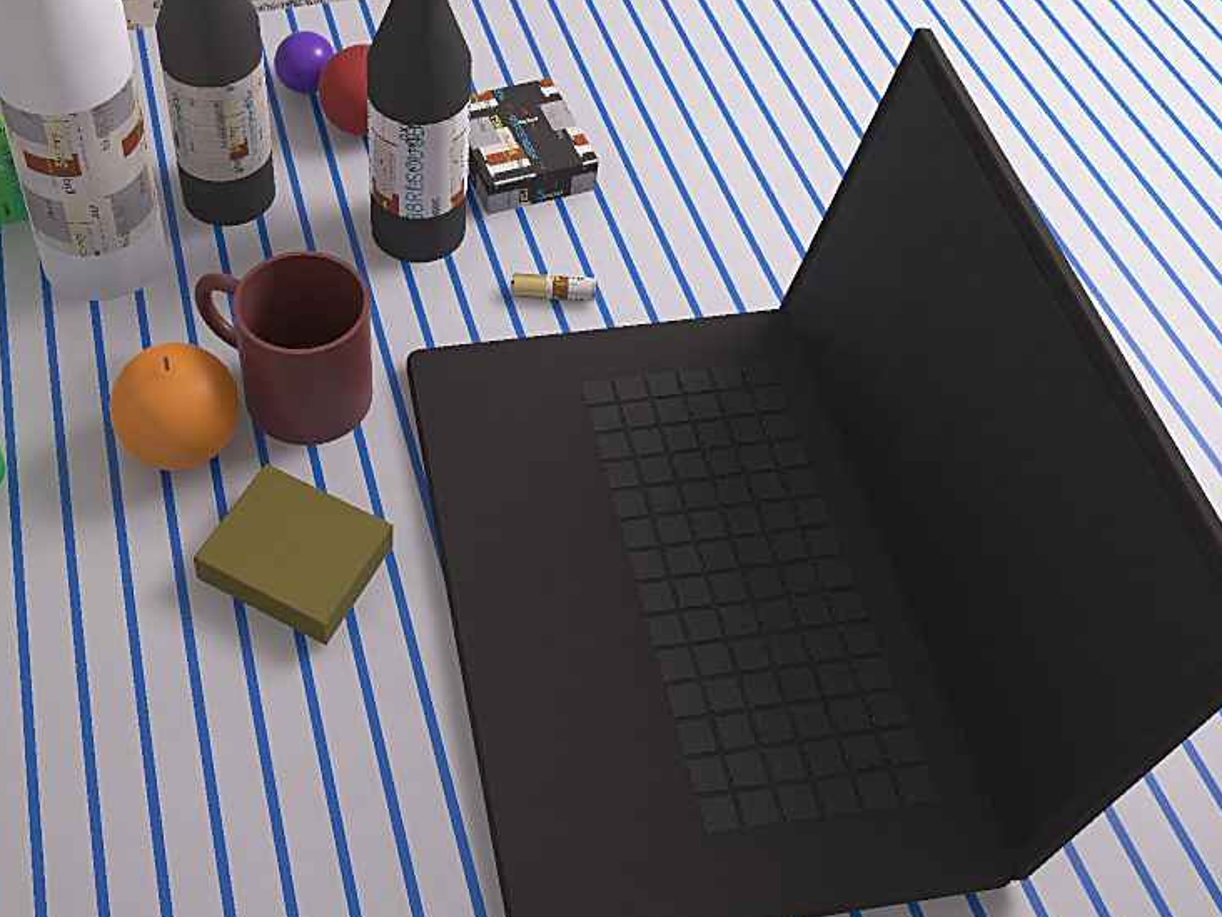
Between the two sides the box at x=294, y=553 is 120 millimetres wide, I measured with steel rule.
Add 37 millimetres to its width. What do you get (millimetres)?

157 millimetres

